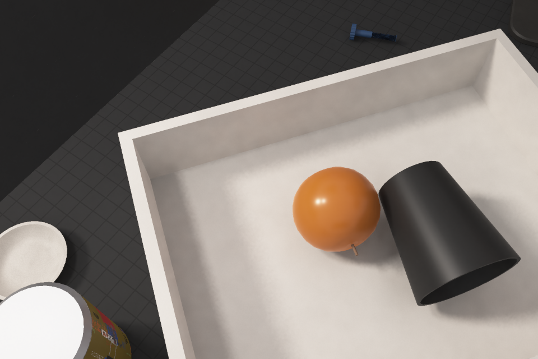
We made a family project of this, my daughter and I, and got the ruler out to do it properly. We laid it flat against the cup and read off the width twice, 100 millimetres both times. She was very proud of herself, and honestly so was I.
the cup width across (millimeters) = 100
